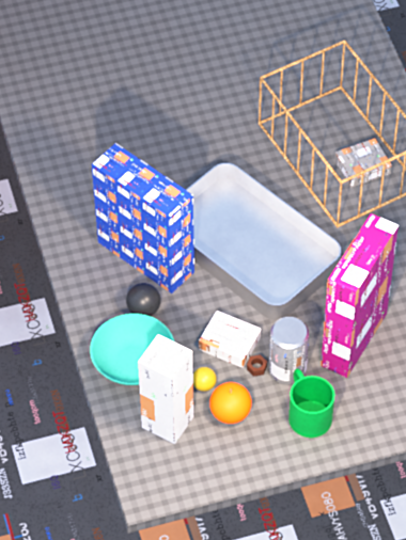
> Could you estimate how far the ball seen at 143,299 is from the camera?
approximately 3.47 m
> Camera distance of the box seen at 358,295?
approximately 3.25 m
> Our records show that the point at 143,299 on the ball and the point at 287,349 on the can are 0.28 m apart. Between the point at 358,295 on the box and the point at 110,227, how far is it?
approximately 0.5 m
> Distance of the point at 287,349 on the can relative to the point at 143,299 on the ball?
0.28 m
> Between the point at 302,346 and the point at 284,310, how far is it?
approximately 0.15 m
